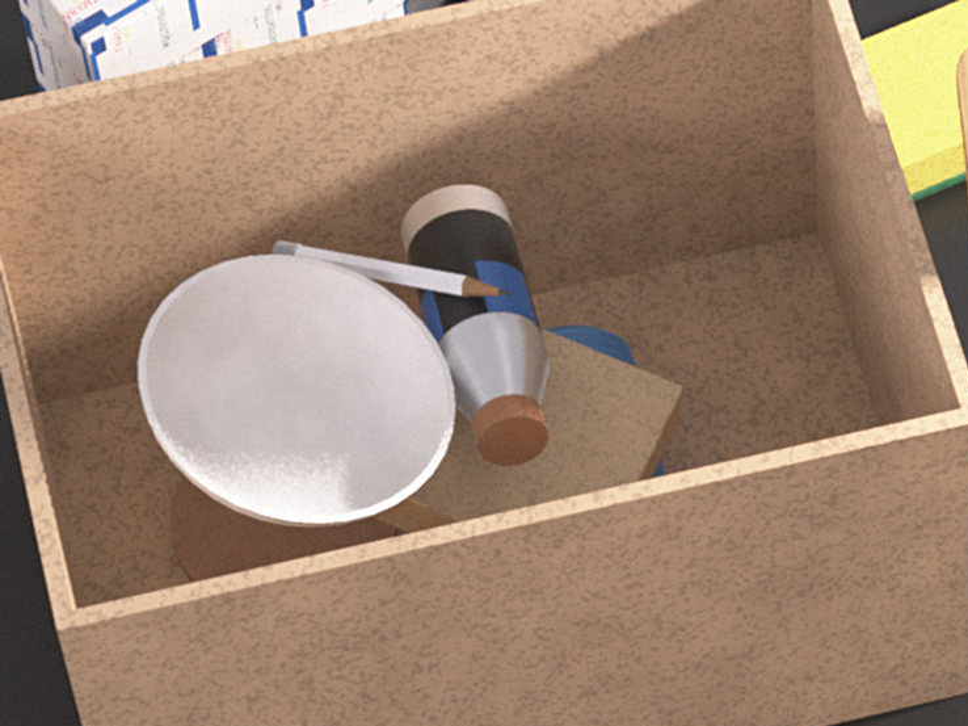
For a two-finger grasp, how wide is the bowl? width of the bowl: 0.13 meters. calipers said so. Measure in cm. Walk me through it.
Actual span ≈ 13.0 cm (your figure)
No estimate is needed, so the answer is 13.0 cm.
